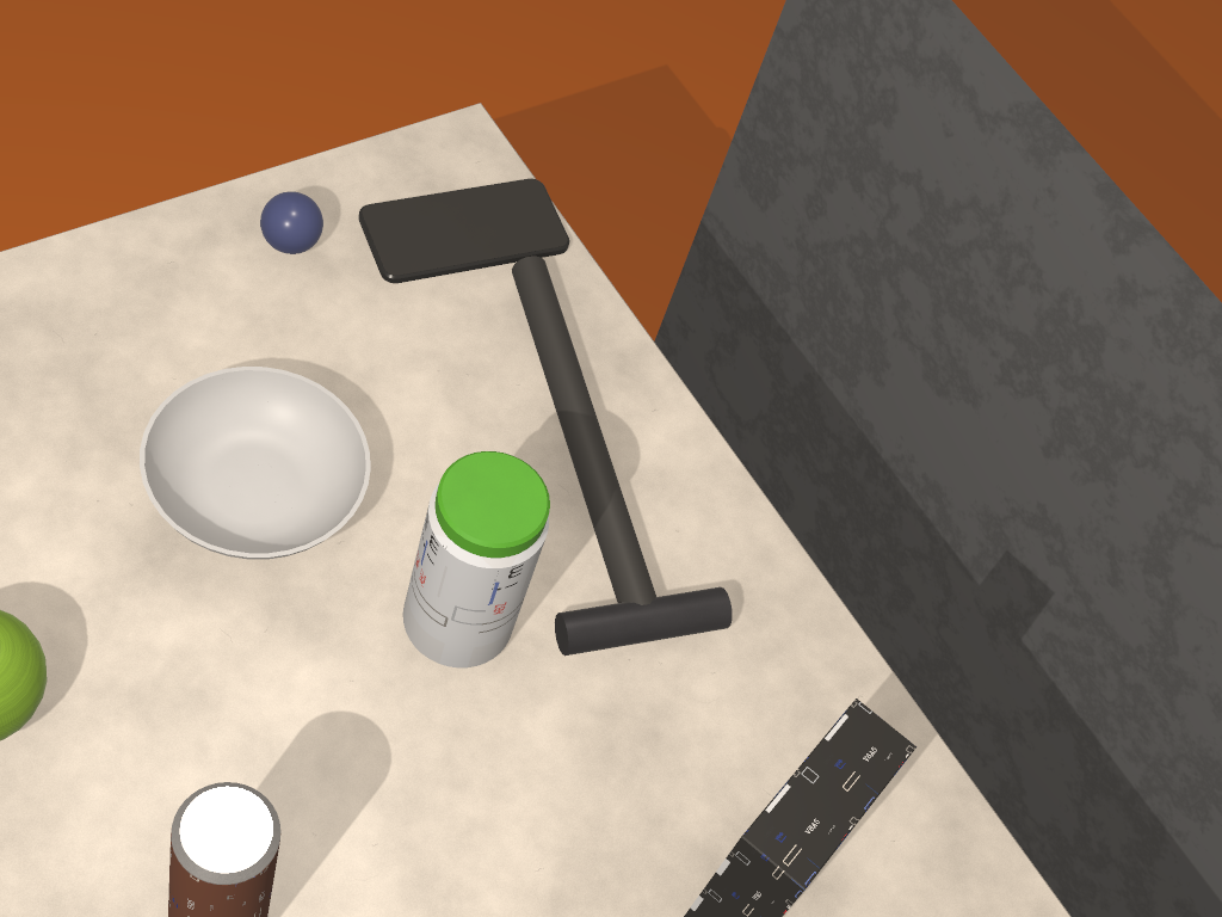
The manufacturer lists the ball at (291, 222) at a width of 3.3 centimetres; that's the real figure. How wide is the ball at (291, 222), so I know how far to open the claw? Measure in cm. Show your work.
Actual size = 3.3 cm (from the question)
So the width is 3.3 cm.
